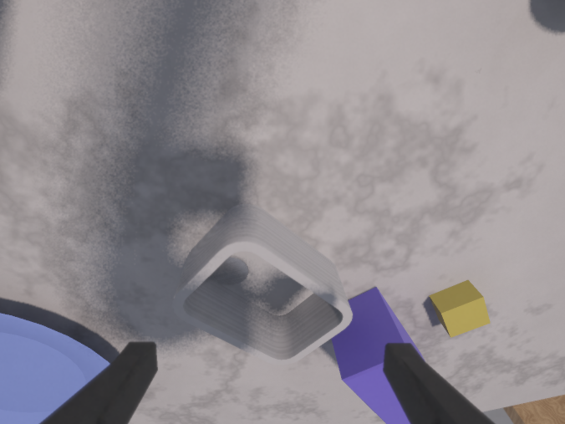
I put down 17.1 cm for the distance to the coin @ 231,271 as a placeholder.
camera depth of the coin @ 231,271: 18.3 cm
